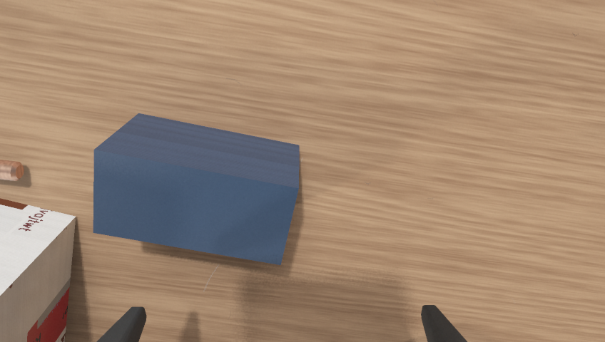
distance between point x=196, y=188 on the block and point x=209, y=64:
4.1 centimetres
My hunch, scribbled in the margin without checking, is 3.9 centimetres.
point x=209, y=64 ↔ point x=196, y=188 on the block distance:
4.1 centimetres
